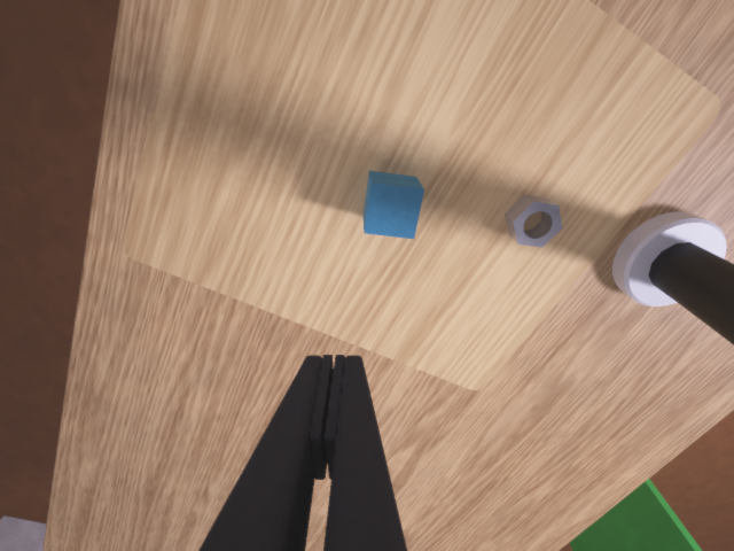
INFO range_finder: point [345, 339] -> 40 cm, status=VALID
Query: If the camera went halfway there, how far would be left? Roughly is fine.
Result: 20 cm
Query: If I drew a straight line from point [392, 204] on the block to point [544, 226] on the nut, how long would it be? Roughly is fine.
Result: 14 cm
